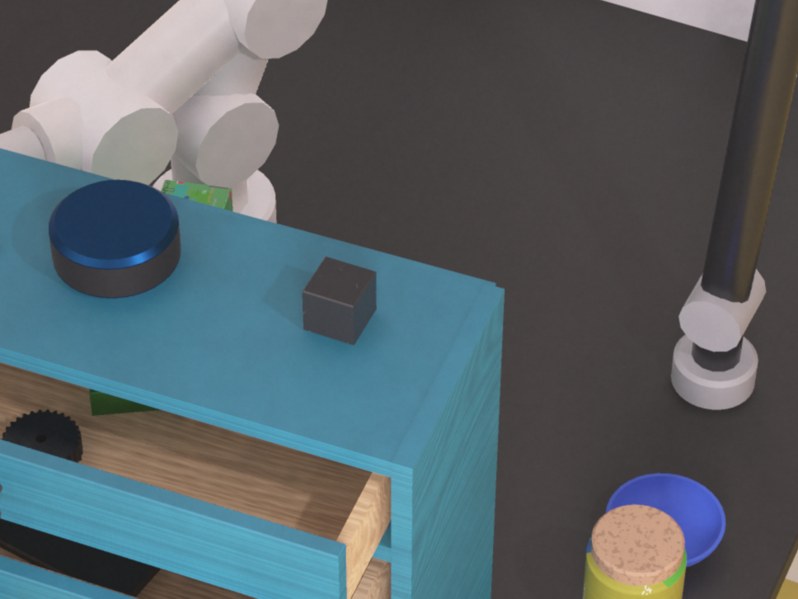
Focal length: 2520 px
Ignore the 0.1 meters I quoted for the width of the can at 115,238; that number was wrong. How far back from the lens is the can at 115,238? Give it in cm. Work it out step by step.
Actual span ≈ 8.4 cm
Edge pixels: (50, 244), (179, 233)
Apparent span = sqrt((179 - 50)^2 + (244 - 233)^2) = 129 px
Distance = focal length * actual span / apparent span = 2520 * 8.4 / 129 = 164.1 cm
